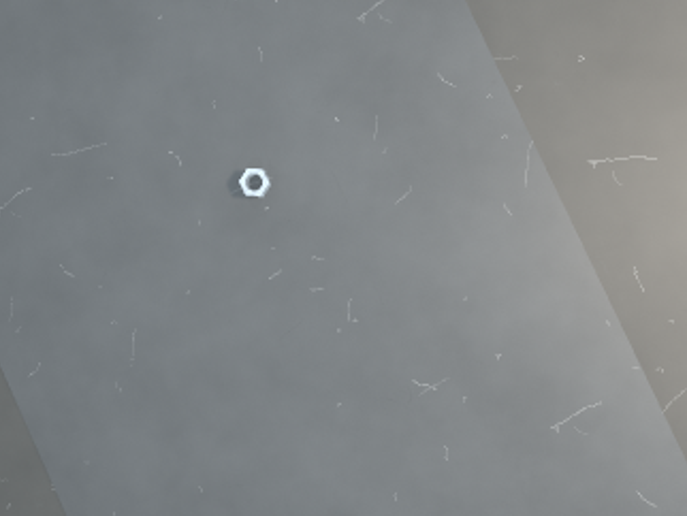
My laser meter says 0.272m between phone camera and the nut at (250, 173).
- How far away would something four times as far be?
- 1.088m
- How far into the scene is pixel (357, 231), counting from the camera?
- 0.276m
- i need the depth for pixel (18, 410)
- 0.289m
